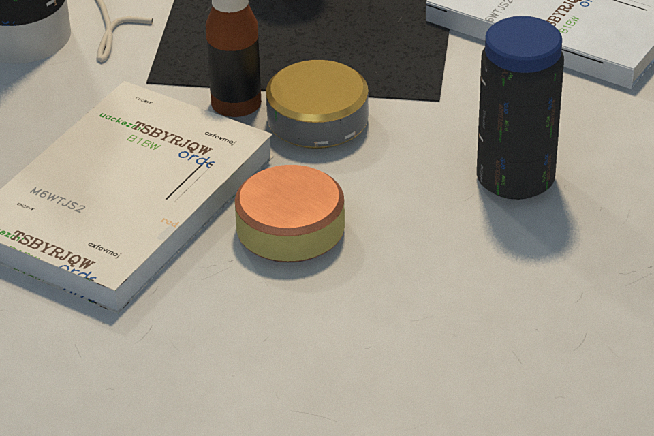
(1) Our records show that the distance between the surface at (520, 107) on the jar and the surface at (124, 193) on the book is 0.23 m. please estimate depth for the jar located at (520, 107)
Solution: It's 1.06 m away.
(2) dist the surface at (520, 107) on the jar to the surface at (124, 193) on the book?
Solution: 0.23 m, going by the figure you gave.
